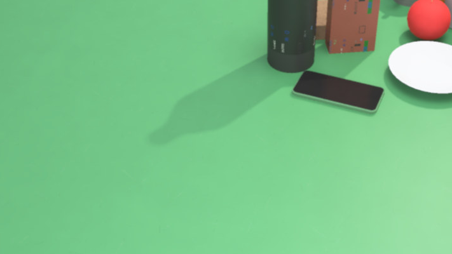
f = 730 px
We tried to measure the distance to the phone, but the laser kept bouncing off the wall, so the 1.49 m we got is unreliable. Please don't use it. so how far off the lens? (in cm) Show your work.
Physical size ≈ 15.2 cm
Opposite edges: (297, 81), (380, 102)
Size in pixels = √((380 − 297)² + (102 − 81)²) = 86 px
Distance = focal length × physical size ÷ size in pixels = 730 × 15.2 ÷ 86 = 129.0 cm
